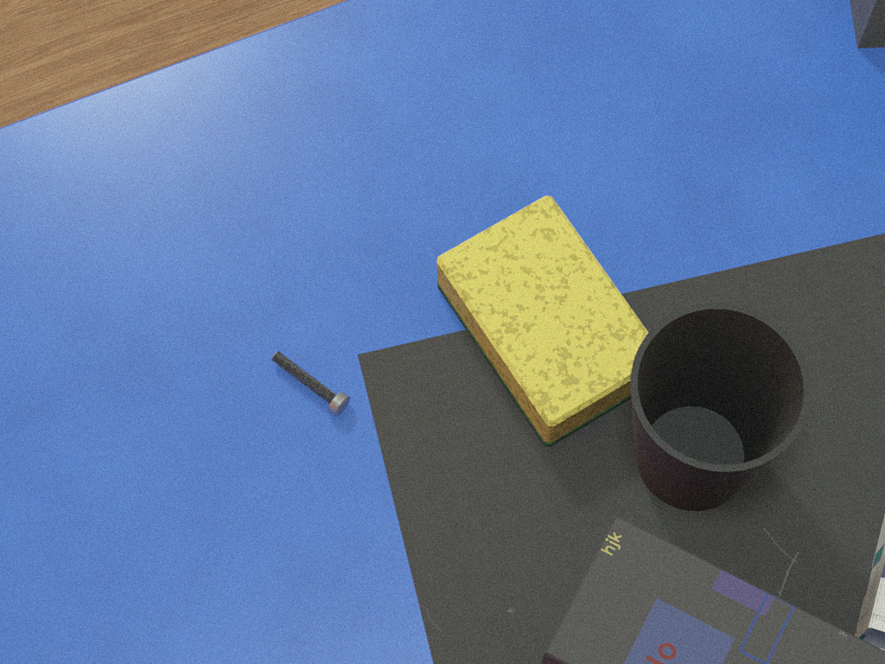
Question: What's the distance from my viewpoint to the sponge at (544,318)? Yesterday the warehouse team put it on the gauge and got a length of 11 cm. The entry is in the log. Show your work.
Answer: Physical span ≈ 11.0 cm (as stated)
Edges: (488, 228), (610, 410)
Apparent span = √((610 − 488)² + (410 − 228)²) = 219 px
Focal length ≈ 1870 px
Distance = focal length × physical span / apparent span = 1870 × 11.0 / 219 = 93.9 cm
